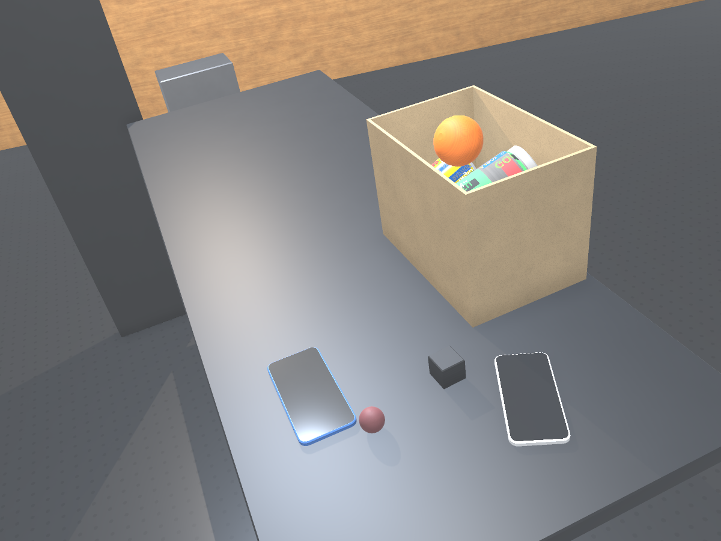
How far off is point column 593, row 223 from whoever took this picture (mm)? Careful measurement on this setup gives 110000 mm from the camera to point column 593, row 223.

I think there's been a mix-up: it looks like 2300 mm, not 110000 mm.

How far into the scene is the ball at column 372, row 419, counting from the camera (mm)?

roughly 770 mm

